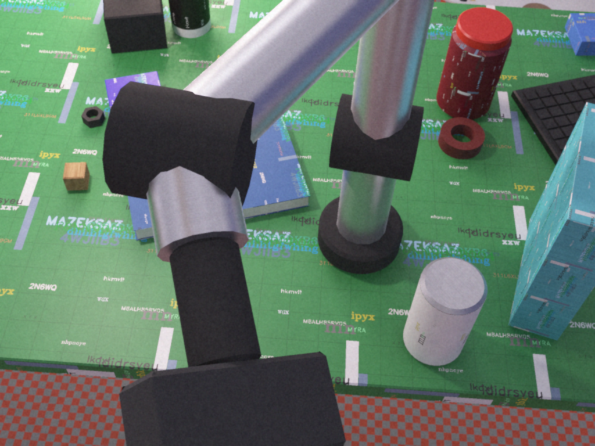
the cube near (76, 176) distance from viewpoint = 90.3 cm
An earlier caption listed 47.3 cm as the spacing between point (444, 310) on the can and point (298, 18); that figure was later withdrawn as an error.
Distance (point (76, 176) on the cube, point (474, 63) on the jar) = 51.6 cm
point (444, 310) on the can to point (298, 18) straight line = 33 cm
